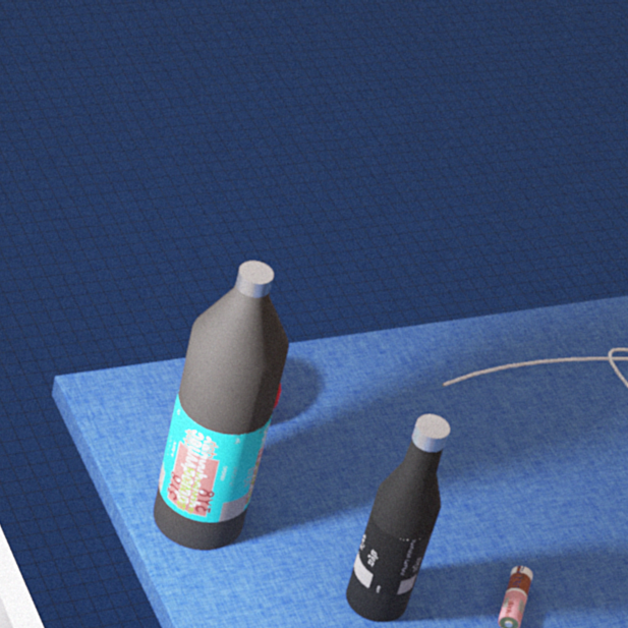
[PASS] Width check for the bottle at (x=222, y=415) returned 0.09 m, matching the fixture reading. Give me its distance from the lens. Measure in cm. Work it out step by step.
Real size ≈ 9.0 cm (given)
Edges: (178, 395), (270, 415)
Size in the image = √((270 − 178)² + (415 − 395)²) = 94 px
Focal length ≈ 2220 px
Depth = focal length × real size ÷ size in the image = 2220 × 9.0 ÷ 94 = 212.6 cm
